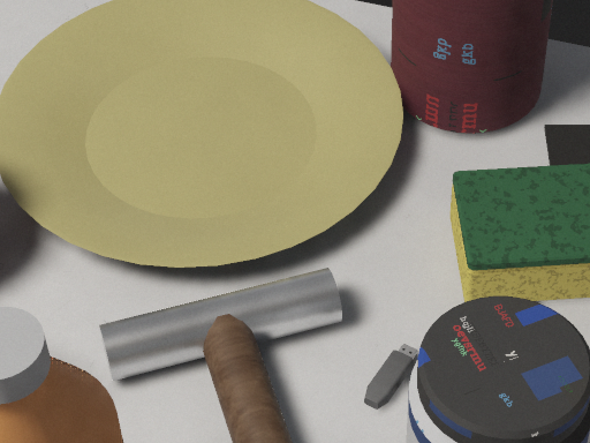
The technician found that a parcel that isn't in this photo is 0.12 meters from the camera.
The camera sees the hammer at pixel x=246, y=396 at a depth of 0.639 meters.
